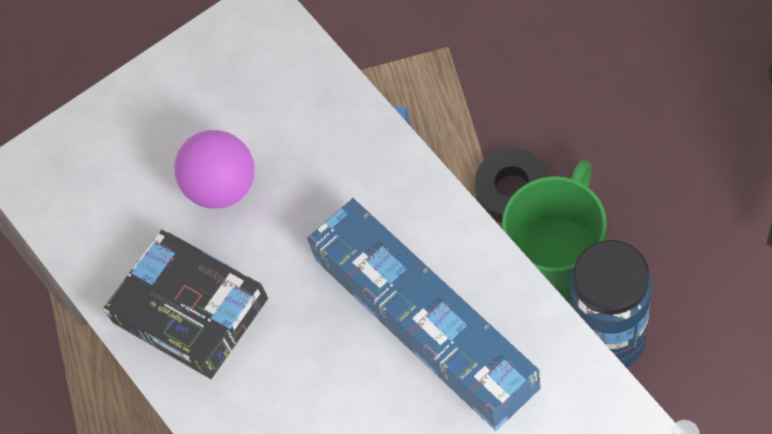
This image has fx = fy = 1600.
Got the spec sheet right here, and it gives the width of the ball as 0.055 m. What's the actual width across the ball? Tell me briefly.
It's 0.055 m.
